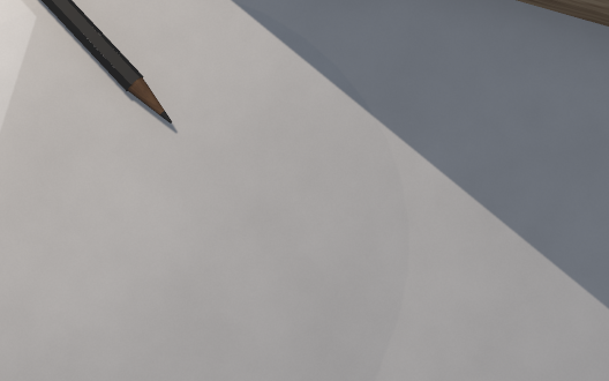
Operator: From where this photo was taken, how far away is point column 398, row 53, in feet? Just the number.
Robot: 4.5
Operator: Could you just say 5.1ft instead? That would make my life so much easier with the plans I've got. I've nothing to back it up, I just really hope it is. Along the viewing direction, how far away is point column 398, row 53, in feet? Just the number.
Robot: 4.5
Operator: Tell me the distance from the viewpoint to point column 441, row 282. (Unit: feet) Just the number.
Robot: 4.4
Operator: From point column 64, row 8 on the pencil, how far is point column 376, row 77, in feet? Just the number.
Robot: 0.5
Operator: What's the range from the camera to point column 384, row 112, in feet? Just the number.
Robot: 4.5
